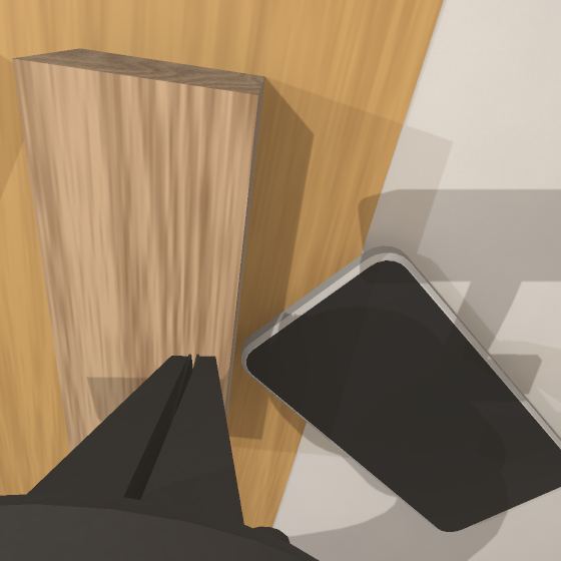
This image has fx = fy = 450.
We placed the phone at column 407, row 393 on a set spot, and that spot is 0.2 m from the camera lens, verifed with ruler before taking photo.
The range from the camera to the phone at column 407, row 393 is 0.2 m.
